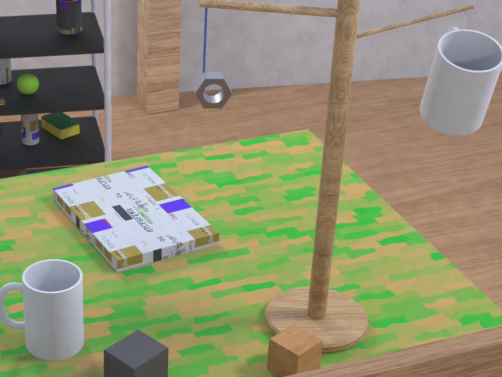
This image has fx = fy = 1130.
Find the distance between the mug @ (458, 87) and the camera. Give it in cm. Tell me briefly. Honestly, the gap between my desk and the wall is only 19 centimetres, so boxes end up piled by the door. Approximately 129 cm.
